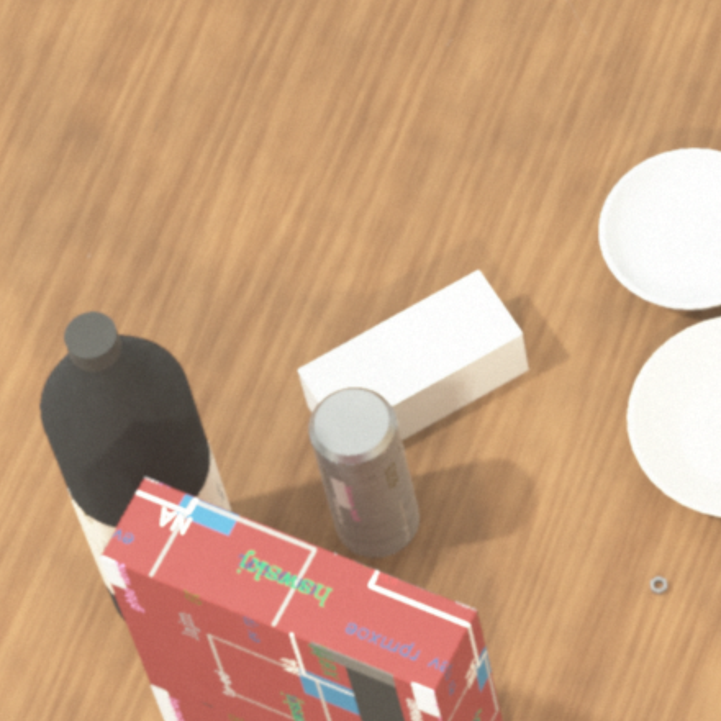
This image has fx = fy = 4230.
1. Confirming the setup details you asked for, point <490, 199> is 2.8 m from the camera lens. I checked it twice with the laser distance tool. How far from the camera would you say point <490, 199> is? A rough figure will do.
2.8 m.
